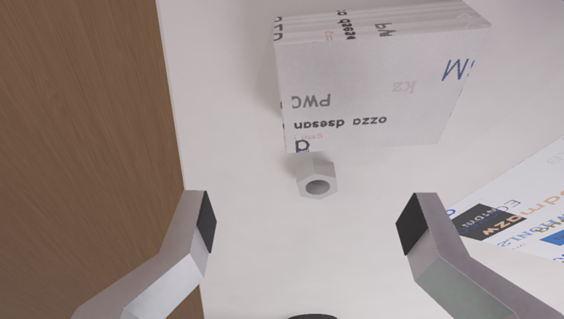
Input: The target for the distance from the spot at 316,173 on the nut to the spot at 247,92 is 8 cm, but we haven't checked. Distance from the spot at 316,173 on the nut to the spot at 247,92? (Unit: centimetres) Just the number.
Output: 6.5
